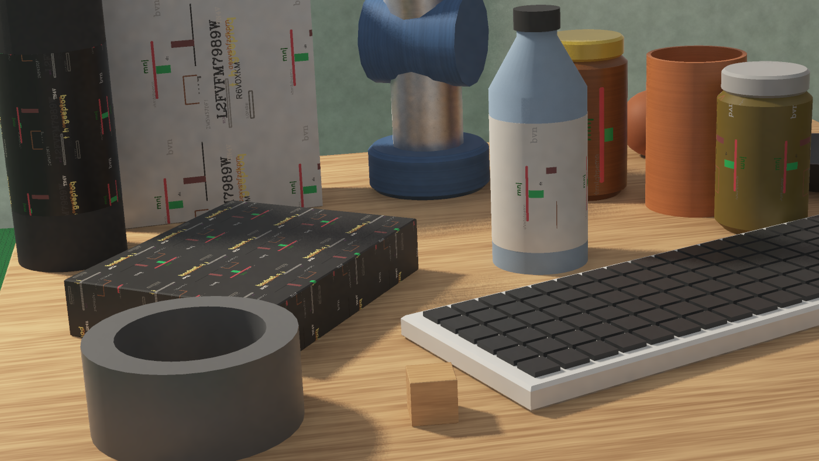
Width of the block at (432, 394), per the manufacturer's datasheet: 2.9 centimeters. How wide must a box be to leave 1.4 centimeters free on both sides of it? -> 5.7 centimeters
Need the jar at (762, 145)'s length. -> about 13.2 centimeters
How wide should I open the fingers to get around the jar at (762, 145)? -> about 7.2 centimeters
